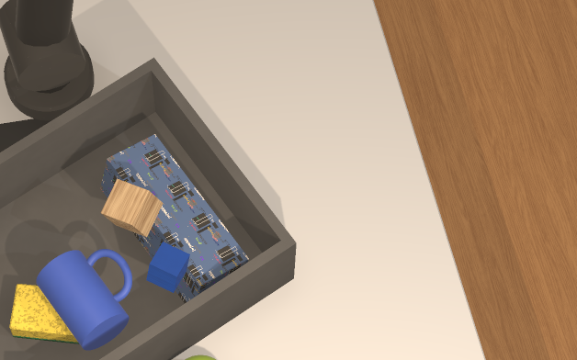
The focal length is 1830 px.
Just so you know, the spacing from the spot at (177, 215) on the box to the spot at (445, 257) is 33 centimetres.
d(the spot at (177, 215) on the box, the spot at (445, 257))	33 centimetres
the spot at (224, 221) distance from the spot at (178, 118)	14 centimetres
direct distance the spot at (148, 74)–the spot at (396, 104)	32 centimetres
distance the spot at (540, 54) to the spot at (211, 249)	104 centimetres
